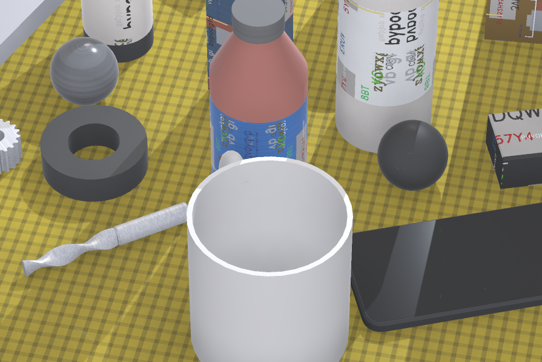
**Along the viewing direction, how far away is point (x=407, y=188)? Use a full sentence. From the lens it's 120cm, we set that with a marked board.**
The range from the camera to point (x=407, y=188) is 120cm.

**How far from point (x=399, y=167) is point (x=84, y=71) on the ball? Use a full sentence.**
Measured in 3D, the distance from point (x=84, y=71) on the ball to point (x=399, y=167) is 17cm.

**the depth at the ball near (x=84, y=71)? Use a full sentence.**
The ball near (x=84, y=71) has a depth from the camera of 123cm.

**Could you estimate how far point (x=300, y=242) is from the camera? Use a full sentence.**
The camera is separated from point (x=300, y=242) by 115cm.

